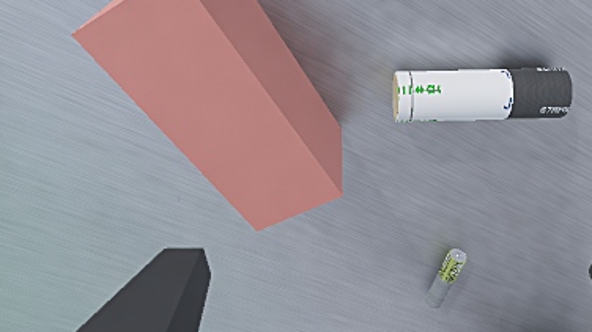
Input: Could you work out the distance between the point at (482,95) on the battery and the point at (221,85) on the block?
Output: The straight-line distance between the point at (482,95) on the battery and the point at (221,85) on the block is 4 inches.
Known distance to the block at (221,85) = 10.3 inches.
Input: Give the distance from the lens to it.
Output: In camera coordinates, the block at (221,85) has a depth of 10.3 inches.
